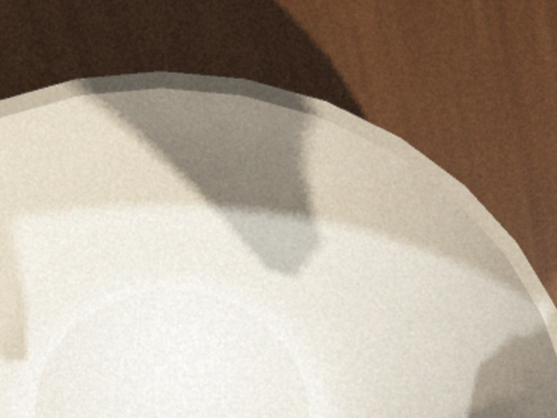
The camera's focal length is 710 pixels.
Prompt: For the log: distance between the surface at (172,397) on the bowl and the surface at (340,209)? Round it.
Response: Approx. 7 centimetres.

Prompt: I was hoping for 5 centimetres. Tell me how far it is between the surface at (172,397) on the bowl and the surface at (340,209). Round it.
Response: Approx. 7 centimetres.

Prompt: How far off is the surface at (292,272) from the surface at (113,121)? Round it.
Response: Approx. 6 centimetres.

